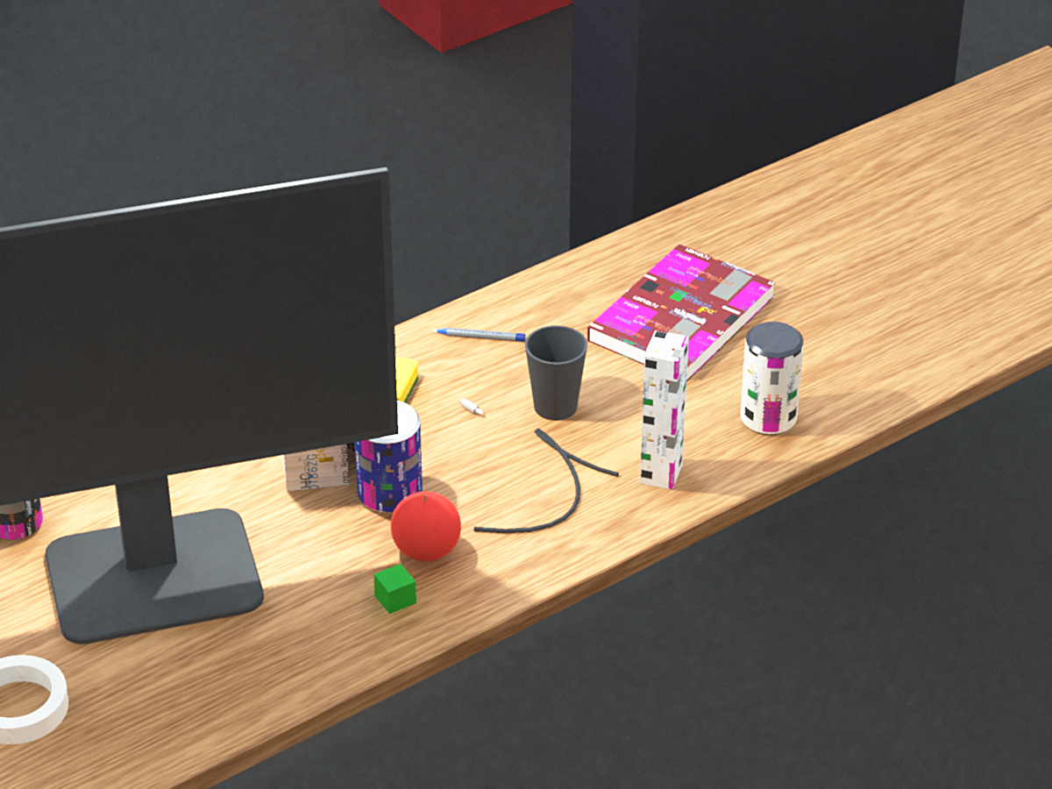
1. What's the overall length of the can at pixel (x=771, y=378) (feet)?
0.4
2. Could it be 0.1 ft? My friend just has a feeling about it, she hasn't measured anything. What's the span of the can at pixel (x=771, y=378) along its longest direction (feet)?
0.4
